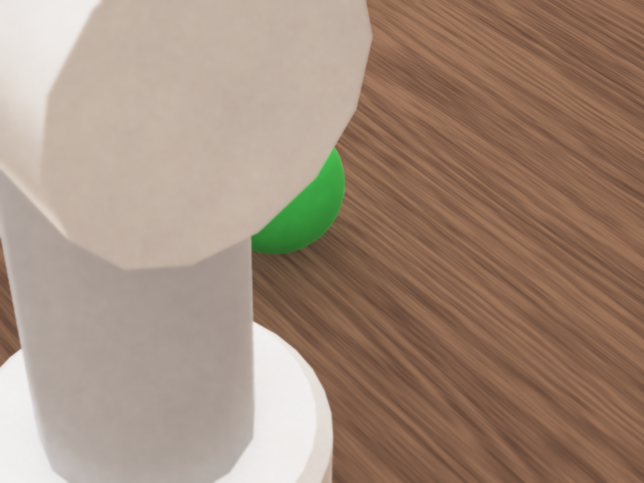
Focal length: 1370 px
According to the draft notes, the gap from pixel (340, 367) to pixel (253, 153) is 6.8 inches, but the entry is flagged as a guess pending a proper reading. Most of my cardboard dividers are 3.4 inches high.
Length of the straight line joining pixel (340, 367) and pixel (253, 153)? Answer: 6.1 inches.
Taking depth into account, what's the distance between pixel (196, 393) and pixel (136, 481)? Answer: 1.1 inches.
